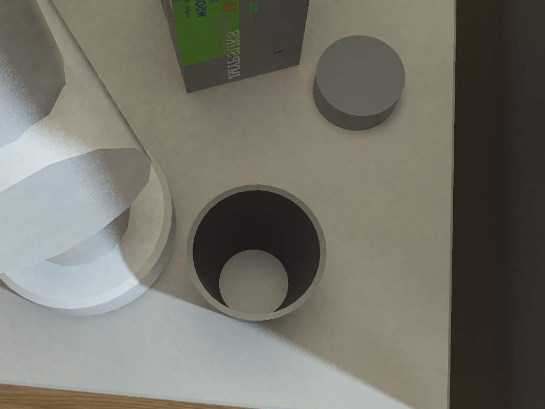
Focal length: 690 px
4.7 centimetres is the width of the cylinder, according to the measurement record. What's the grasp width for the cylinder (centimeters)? 4.7
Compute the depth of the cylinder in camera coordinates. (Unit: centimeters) 37
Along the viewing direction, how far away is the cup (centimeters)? 36.3
